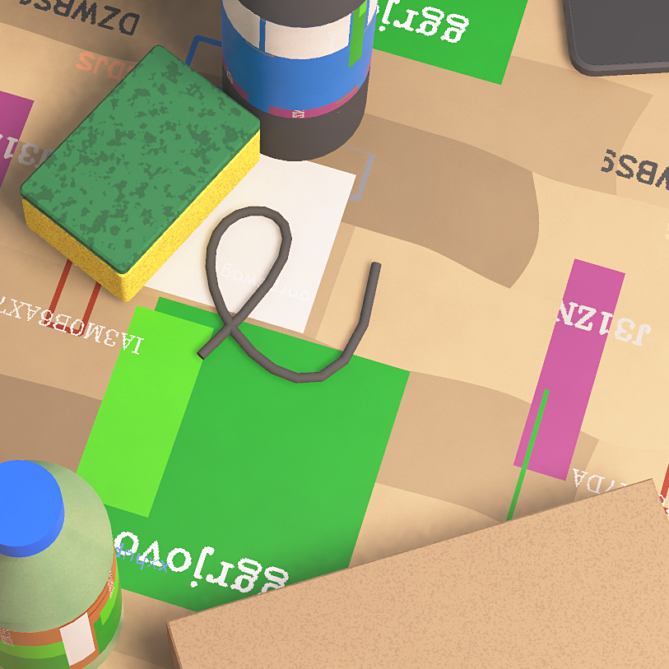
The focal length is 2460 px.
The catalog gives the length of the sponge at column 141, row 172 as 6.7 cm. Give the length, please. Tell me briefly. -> 6.7 cm.
